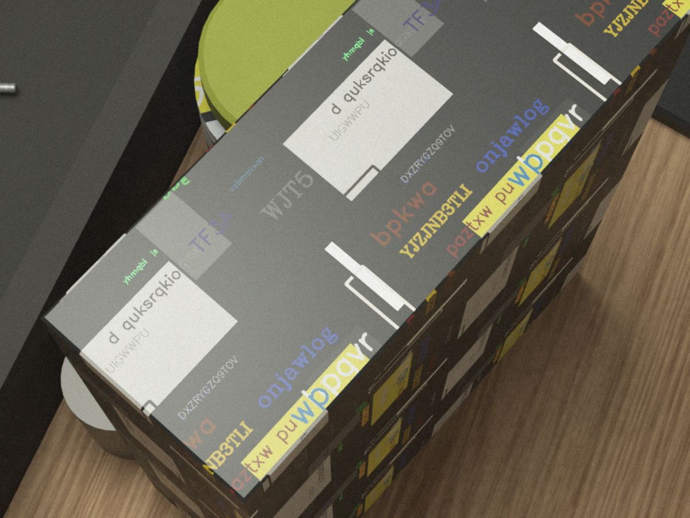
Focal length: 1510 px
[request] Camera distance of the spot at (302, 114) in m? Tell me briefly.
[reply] The depth is 0.361 meters.
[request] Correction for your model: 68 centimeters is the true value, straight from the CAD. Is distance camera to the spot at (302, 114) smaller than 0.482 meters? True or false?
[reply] False.
